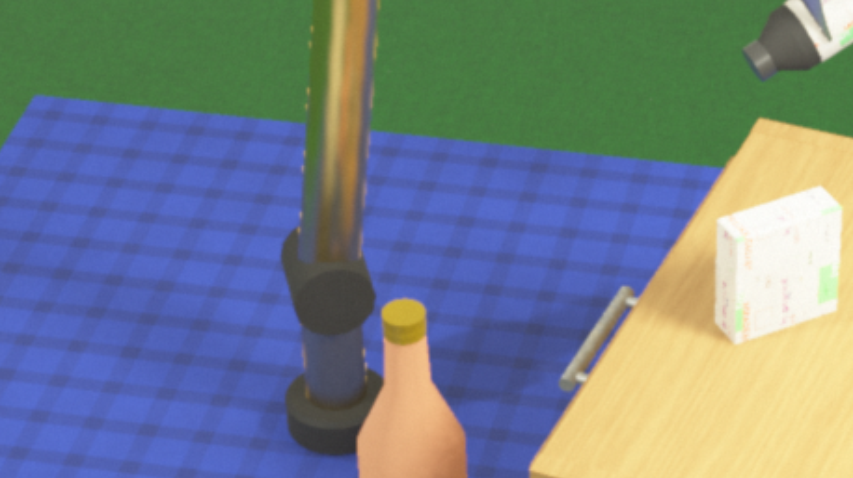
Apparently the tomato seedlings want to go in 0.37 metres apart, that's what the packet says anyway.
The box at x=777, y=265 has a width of 0.08 metres.
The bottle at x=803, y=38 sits 2.2 metres from the camera.
